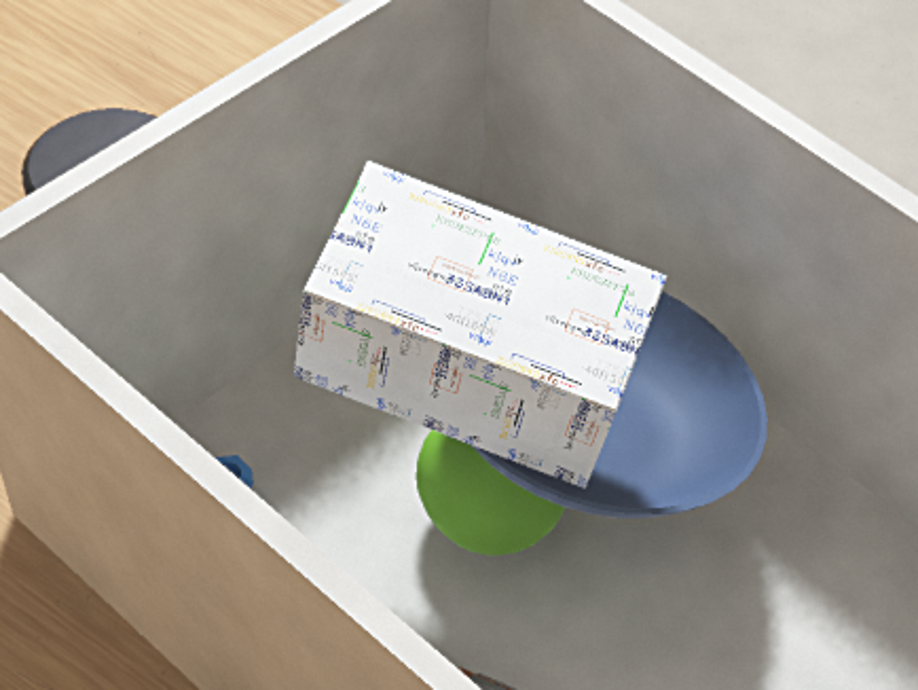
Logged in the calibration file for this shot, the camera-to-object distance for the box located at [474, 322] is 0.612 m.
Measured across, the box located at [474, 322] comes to 0.104 m.
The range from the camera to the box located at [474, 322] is 0.612 m.
